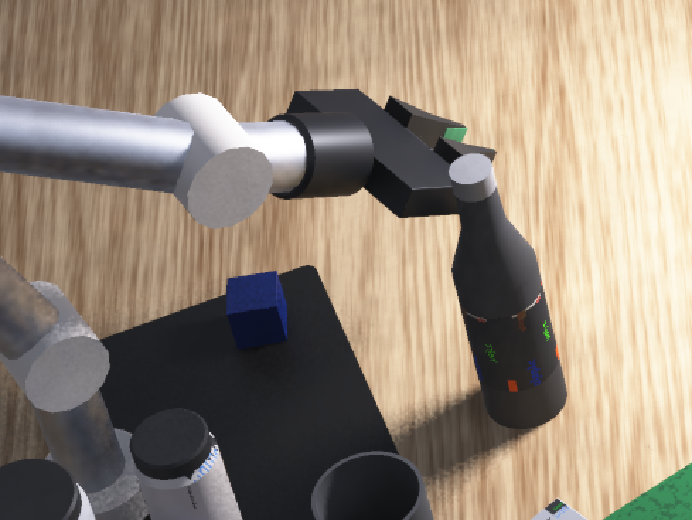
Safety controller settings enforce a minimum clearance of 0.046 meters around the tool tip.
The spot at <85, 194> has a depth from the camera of 2.8 meters.
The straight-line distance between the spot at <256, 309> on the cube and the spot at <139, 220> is 0.2 meters.
